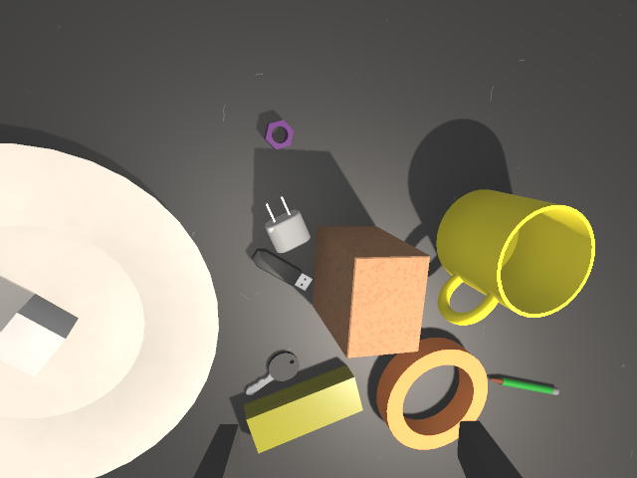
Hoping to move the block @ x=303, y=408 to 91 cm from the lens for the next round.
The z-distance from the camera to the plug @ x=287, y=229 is 32.3 cm.
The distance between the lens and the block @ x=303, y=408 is 36.8 cm.
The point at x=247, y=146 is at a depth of 32.1 cm.
